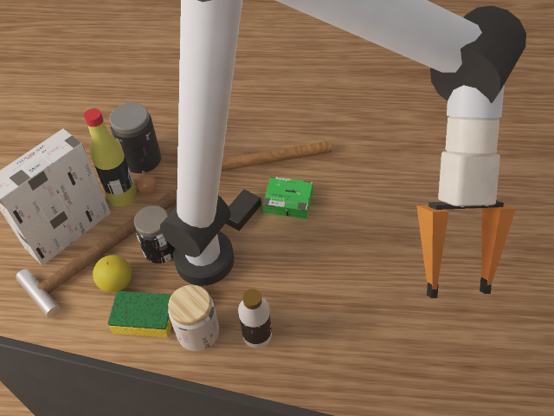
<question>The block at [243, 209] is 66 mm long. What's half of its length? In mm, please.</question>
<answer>33</answer>
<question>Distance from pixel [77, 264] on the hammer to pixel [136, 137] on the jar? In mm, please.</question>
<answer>221</answer>
